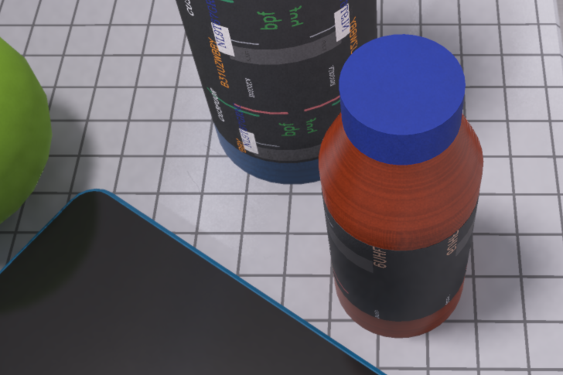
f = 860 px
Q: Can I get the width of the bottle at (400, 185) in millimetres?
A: Width-wise, the bottle at (400, 185) comes in at 42mm.
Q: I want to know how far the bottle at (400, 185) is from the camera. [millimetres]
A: Along the camera's viewing axis, the bottle at (400, 185) is 211mm out.
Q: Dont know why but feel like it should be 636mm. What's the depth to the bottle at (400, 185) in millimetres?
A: The depth of the bottle at (400, 185) is 211mm.
